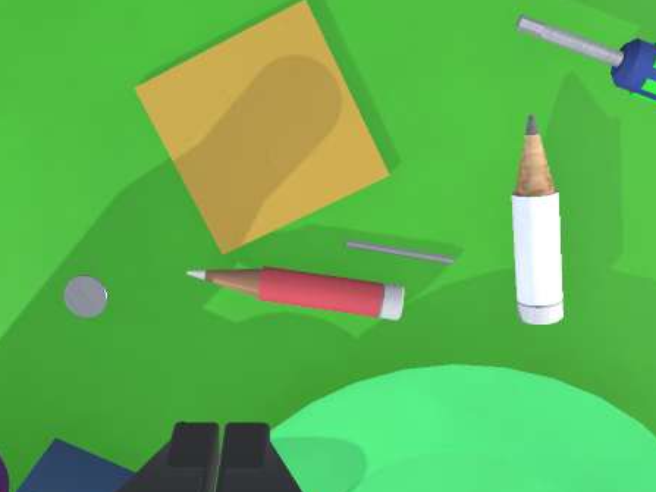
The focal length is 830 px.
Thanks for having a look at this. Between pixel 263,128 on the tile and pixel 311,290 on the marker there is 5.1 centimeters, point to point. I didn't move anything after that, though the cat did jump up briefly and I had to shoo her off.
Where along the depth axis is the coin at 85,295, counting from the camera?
26.5 centimeters.
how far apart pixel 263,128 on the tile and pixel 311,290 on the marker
5.1 centimeters.
